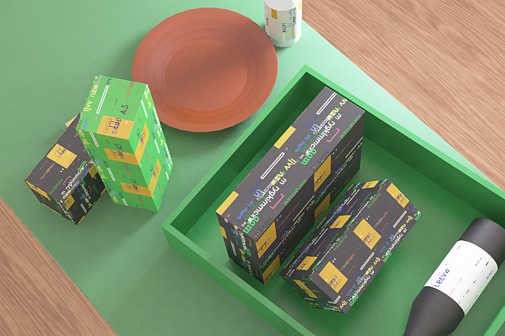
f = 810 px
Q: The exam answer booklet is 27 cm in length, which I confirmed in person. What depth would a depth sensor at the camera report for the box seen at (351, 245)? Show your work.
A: Real span: about 18.2 cm
Edges: (306, 301), (397, 189)
Span in pixels = sqrt((397 - 306)^2 + (301 - 189)^2) = 144 px
Distance from the camera = focal length * real span / span in pixels = 810 * 18.2 / 144 = 102.4 cm
